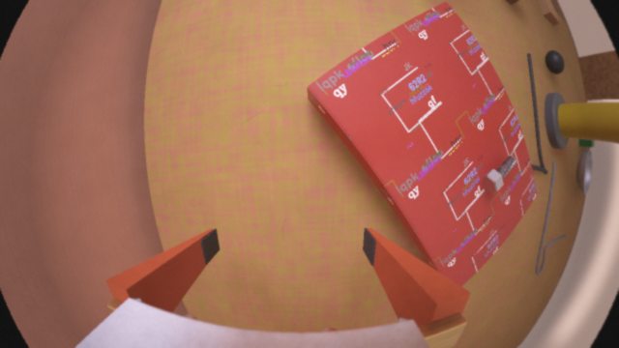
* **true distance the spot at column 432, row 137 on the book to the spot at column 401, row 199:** 5 centimetres
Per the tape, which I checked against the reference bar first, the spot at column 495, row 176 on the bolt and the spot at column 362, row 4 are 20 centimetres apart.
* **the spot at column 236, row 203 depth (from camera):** 18 centimetres
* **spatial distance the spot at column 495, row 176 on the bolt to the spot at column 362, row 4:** 20 centimetres
